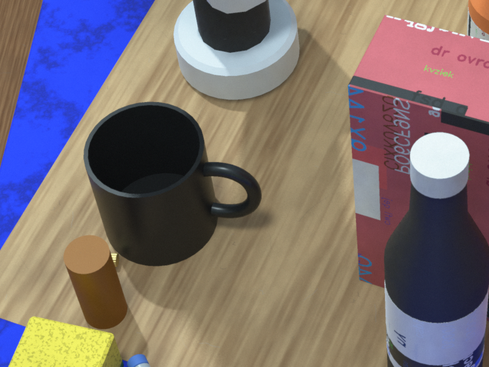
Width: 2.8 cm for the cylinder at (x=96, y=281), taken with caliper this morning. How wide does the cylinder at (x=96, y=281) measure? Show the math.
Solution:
Real size ≈ 2.8 cm (given)
There's nothing to calculate: the width is 2.8 cm.
